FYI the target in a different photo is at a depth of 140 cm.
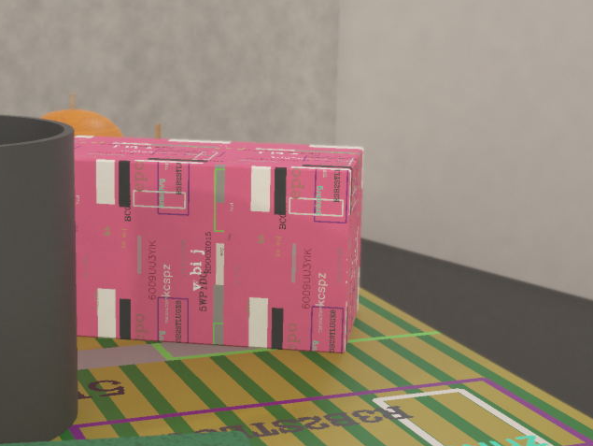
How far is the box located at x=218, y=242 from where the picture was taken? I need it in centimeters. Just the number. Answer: 49.6
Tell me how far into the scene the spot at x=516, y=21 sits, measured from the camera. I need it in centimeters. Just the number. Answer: 387.6
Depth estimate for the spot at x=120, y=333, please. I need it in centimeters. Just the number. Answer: 50.9
